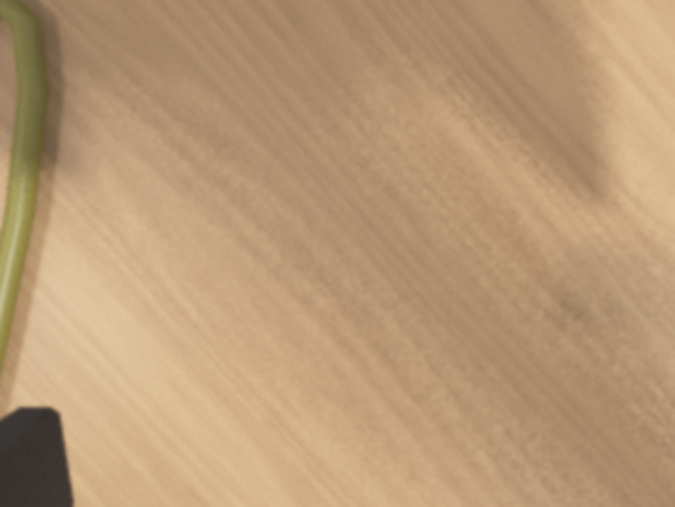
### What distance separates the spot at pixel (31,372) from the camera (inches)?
9.2 inches.

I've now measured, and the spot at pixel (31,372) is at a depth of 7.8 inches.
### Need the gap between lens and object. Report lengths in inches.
7.8 inches.

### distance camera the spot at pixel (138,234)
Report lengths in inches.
7.5 inches.

